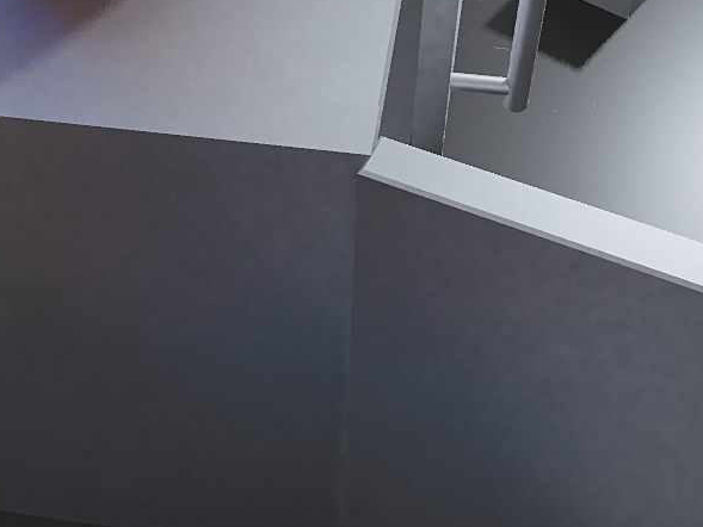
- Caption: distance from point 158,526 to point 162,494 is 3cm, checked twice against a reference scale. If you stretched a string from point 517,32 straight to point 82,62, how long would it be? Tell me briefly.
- It comes to 30cm.
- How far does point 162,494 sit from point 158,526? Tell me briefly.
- Straight line: 3cm.
